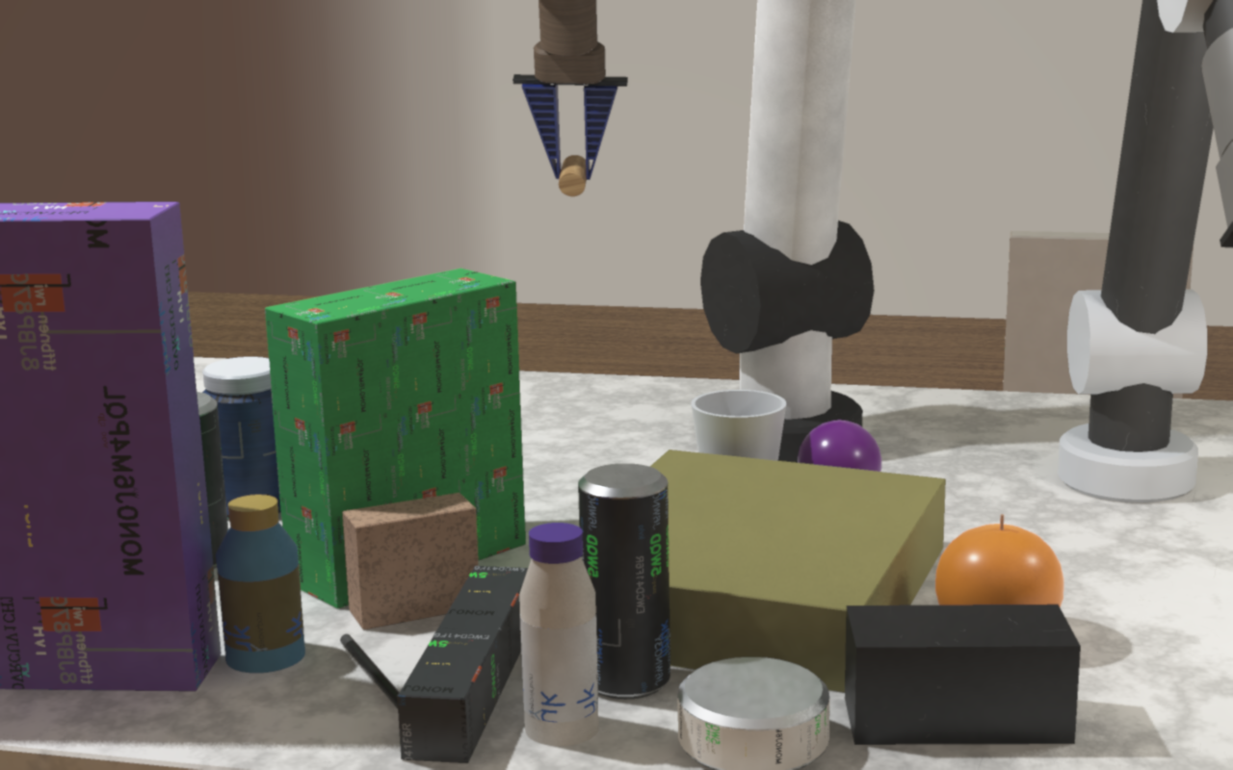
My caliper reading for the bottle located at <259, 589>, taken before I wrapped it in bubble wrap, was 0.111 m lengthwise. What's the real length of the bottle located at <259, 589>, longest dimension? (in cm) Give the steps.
True span = 11.1 cm (given)
So the length is 11.1 cm.
